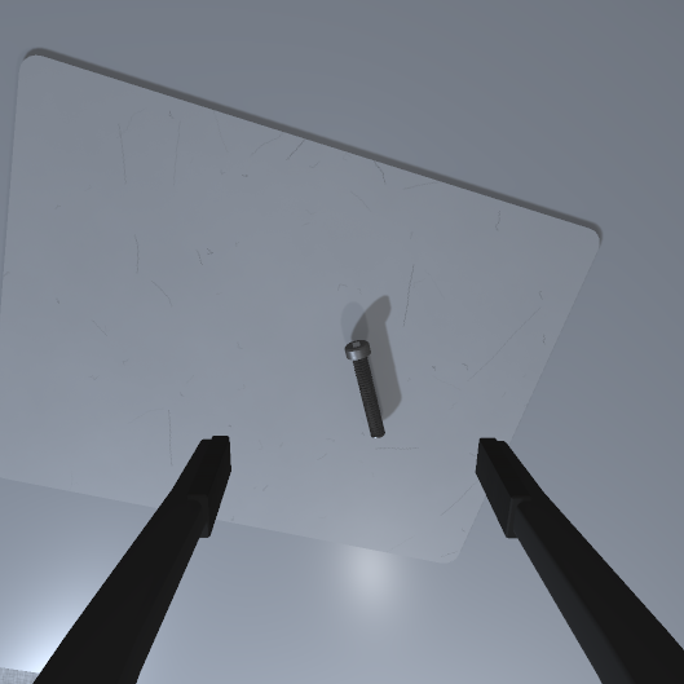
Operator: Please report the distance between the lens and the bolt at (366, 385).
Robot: 391 mm
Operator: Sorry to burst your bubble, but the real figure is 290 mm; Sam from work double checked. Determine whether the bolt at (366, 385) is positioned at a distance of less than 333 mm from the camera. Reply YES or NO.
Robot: YES
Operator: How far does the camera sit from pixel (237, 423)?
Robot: 304 mm
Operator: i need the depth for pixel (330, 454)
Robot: 315 mm
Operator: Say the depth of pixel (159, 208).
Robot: 261 mm
